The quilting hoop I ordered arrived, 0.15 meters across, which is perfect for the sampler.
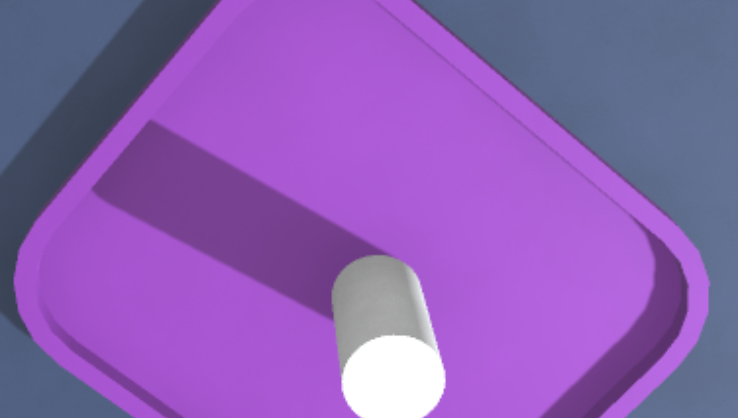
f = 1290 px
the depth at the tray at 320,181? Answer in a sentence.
The tray at 320,181 has a depth from the camera of 0.48 meters.
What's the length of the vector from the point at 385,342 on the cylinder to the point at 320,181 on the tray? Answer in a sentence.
Between the point at 385,342 on the cylinder and the point at 320,181 on the tray, the distance is 0.07 meters.
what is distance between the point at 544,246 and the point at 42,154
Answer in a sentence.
The 3D distance between the point at 544,246 and the point at 42,154 comes to 0.19 meters.
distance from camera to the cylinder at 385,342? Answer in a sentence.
The cylinder at 385,342 has a depth from the camera of 0.43 meters.
